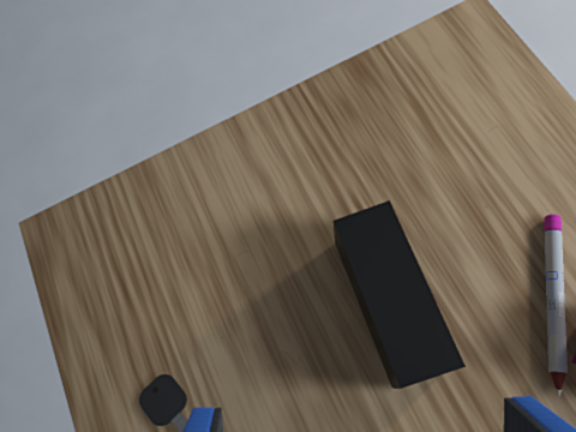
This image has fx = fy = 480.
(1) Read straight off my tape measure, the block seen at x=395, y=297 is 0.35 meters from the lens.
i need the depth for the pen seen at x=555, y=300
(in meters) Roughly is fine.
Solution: 0.39 meters.
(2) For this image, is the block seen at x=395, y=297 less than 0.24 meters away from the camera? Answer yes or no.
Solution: No.
